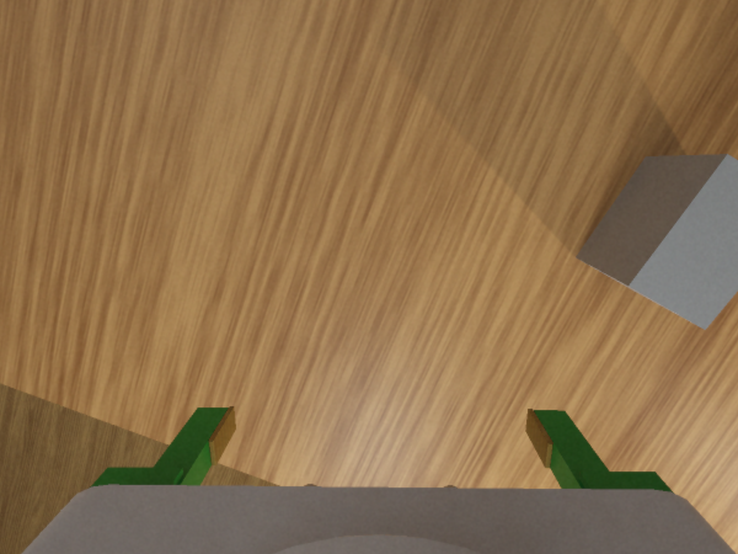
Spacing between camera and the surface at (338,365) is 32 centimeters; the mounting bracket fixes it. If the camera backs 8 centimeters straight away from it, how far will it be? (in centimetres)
40 centimeters
